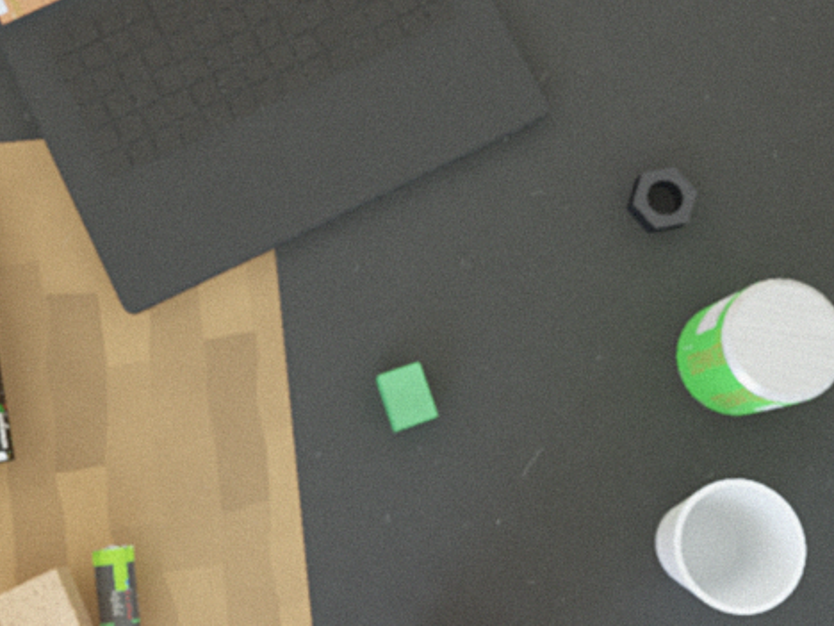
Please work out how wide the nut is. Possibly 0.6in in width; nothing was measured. About 1.7in.
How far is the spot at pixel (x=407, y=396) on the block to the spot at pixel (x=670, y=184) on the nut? Roughly 9.1in.
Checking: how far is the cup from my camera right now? That's 38.6in.
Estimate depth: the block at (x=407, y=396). 38.7in, roughly.
